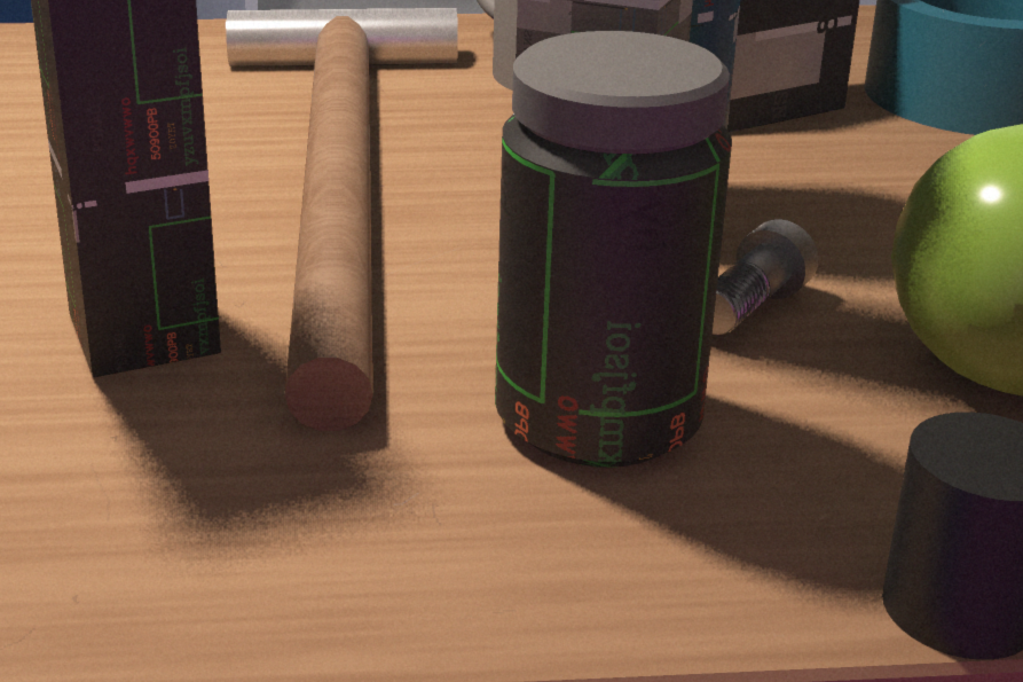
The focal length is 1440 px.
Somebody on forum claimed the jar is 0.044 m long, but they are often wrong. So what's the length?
Probably 0.117 m.
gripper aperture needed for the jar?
Roughly 0.057 m.
